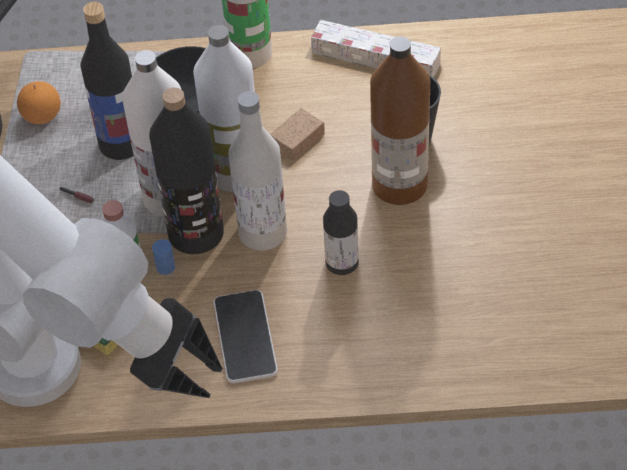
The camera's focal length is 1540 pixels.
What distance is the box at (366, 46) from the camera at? 8.5 ft or so.
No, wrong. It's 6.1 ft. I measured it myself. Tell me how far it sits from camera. From what you told me, 6.1 ft.
